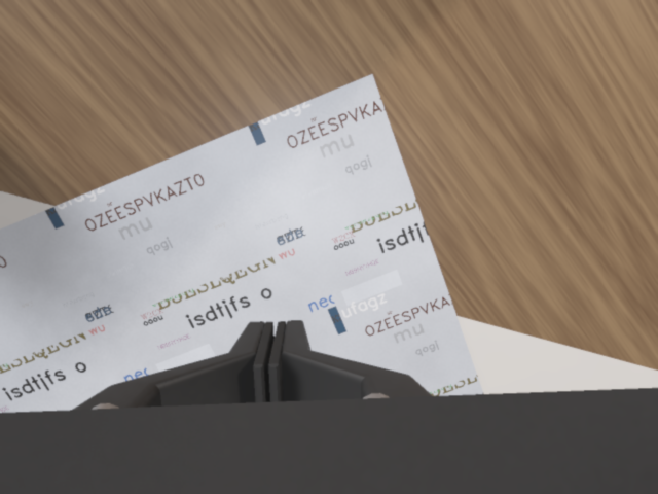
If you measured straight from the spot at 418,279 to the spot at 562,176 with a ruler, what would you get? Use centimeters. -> Roughly 7.4 cm
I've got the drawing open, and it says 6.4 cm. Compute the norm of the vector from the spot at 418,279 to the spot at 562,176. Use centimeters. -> 6.4 cm
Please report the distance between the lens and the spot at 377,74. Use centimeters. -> Roughly 15.6 cm
